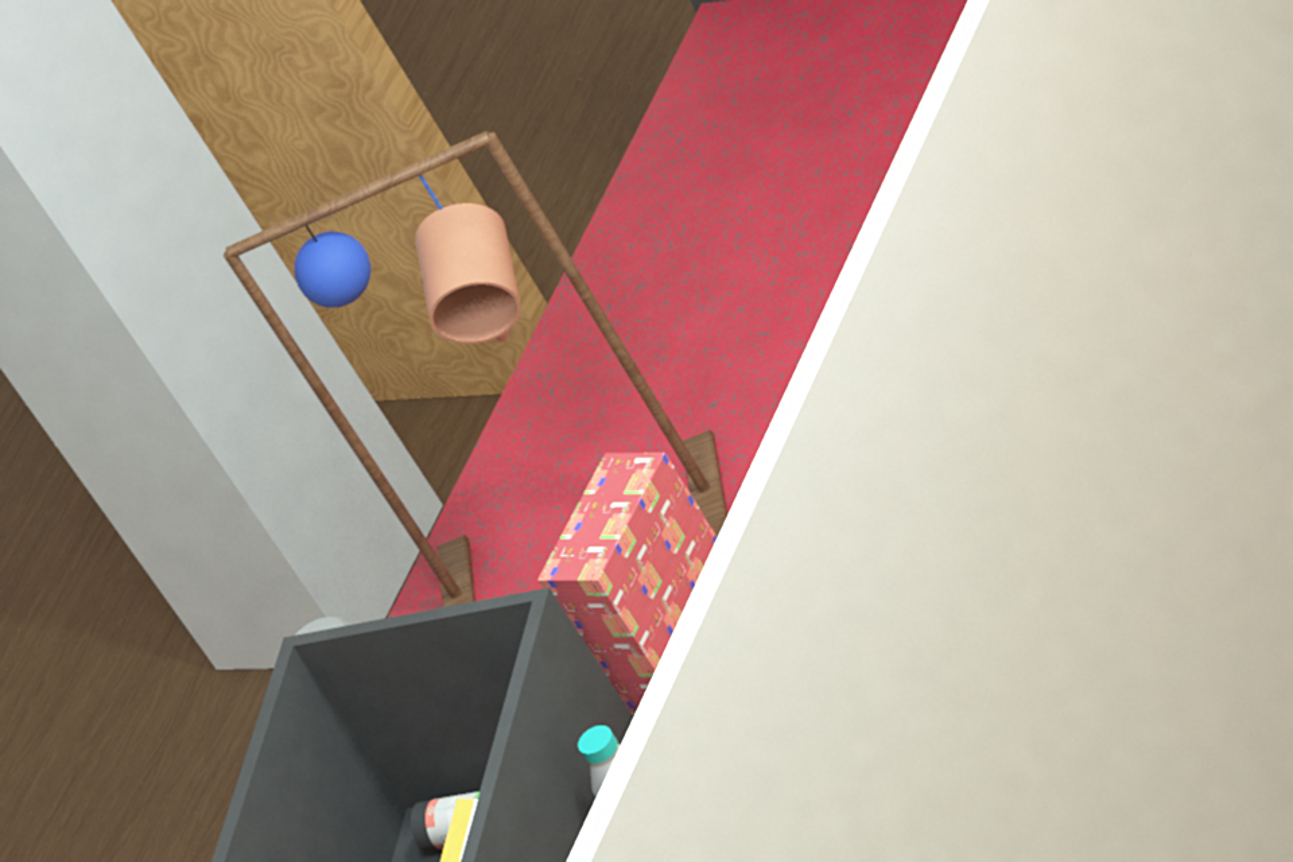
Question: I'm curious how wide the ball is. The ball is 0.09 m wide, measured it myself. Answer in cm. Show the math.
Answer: Physical span = 9.0 cm (as stated)
So the width is 9.0 cm.
